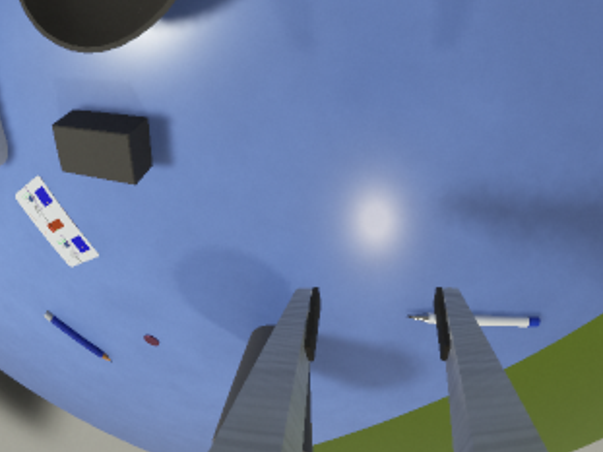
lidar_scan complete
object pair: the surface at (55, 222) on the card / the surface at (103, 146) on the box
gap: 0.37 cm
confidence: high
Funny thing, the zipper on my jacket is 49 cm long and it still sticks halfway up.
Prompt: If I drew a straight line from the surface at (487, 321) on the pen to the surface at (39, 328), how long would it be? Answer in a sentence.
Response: My estimate is 55 cm.

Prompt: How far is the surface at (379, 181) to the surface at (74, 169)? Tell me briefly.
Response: 19 cm or so.

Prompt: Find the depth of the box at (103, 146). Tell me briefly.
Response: About 19.2 cm from the camera.

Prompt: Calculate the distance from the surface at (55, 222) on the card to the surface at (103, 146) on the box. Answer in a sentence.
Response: Roughly 13.6 cm. The 0.37 cm figure must have the wrong number or unit.

